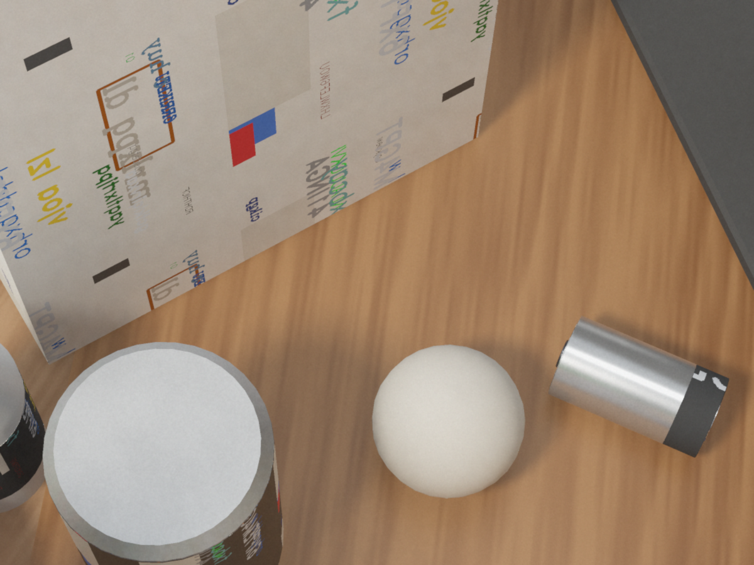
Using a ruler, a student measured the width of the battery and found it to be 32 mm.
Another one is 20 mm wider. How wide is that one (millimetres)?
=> 52 mm.
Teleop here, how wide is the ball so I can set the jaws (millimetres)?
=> Approx. 55 mm.
